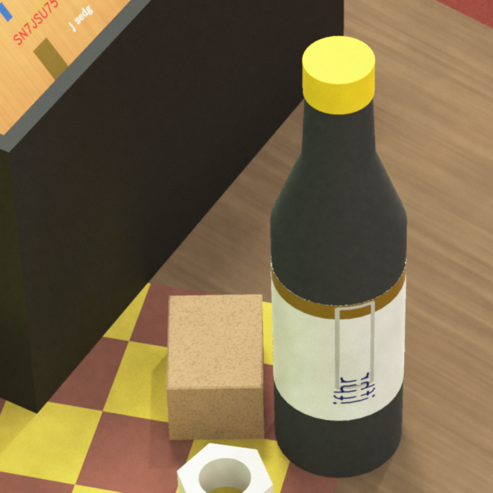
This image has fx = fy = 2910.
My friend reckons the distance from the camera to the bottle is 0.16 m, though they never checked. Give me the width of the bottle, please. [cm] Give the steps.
Depth ≈ 127.6 cm
Opposite edges: (270, 256), (406, 256)
Apparent size = 406 - 270 = 136 px
Real size = depth × apparent size / focal length = 127.6 × 136 / 2910 = 6.0 cm
